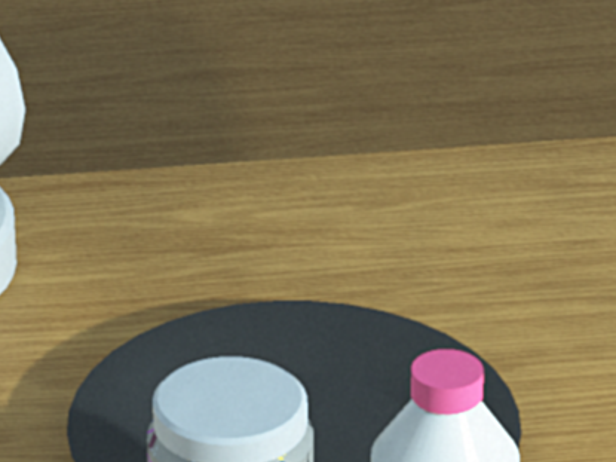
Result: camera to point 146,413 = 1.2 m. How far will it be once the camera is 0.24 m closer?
0.96 m
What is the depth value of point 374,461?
1.06 m
